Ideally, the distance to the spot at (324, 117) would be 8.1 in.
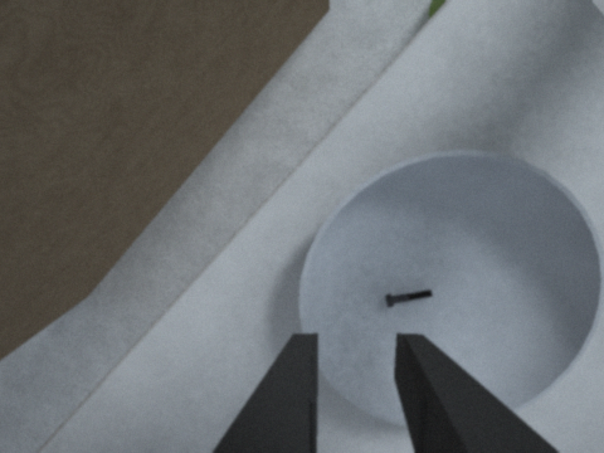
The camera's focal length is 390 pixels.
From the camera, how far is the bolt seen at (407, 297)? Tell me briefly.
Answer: I'd estimate 10.9 in.
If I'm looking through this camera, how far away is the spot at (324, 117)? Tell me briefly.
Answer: Its depth is about 35.6 in.
